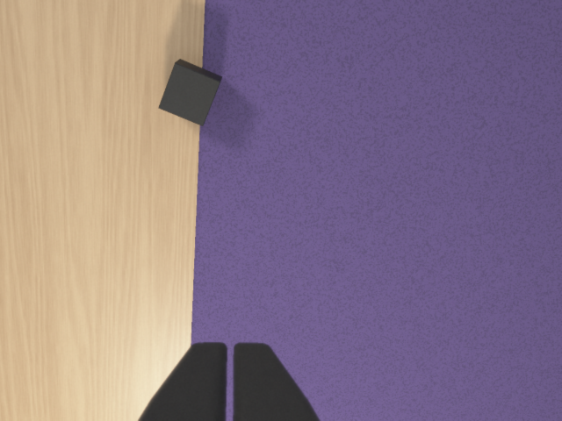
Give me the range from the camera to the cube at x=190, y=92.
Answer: 33.4 cm
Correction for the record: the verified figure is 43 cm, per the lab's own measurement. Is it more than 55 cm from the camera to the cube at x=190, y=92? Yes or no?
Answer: No
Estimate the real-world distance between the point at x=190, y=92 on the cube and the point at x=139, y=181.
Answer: 10.2 cm
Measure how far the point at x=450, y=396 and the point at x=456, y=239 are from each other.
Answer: 16.9 cm
